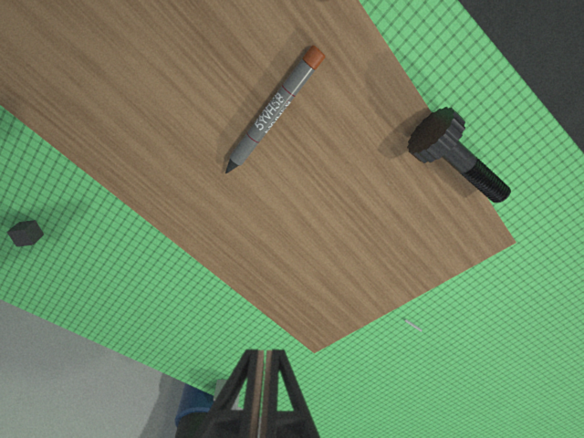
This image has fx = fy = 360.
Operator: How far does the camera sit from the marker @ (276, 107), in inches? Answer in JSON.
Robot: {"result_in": 12}
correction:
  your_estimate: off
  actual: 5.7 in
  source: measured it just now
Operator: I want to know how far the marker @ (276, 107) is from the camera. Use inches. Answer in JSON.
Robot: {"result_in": 5.7}
